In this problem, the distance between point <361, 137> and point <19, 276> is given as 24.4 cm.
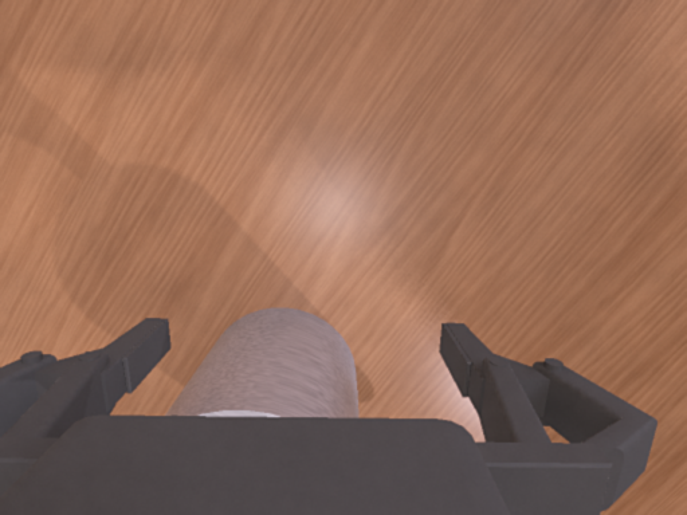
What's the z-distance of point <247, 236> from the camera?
24.9 cm
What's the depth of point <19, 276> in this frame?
25.5 cm
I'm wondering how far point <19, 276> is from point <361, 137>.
24.4 cm
